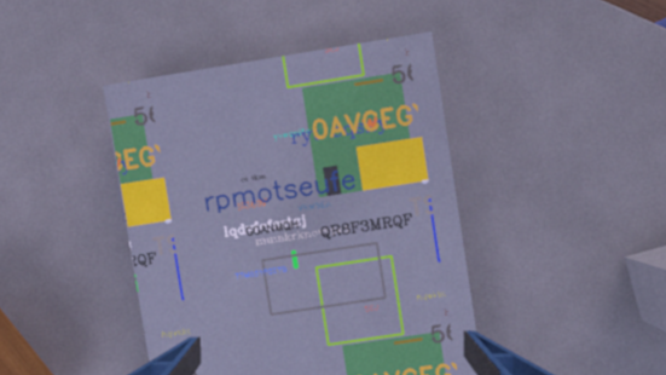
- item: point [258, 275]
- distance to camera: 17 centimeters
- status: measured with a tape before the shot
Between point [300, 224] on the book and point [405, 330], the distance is 6.1 centimeters.
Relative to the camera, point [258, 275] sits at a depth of 17 centimeters.
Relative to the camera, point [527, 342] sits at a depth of 19.3 centimeters.
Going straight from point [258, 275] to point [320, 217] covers 3.5 centimeters.
